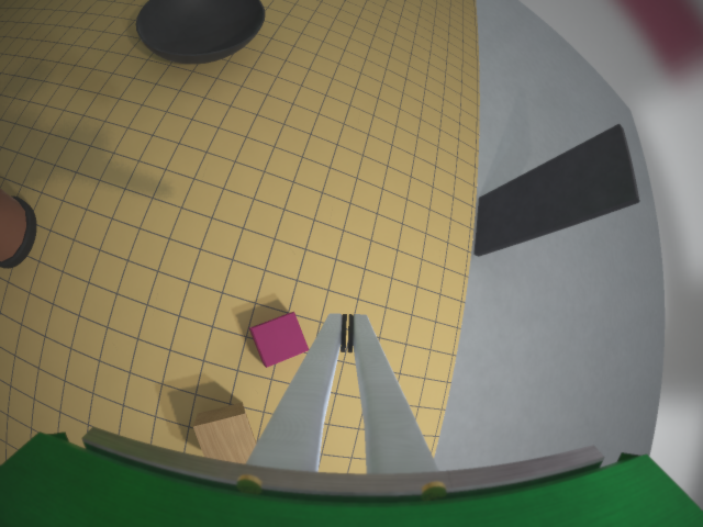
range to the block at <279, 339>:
349 mm
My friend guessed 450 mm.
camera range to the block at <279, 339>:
349 mm
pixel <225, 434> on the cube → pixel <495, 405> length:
1715 mm
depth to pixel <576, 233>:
2187 mm
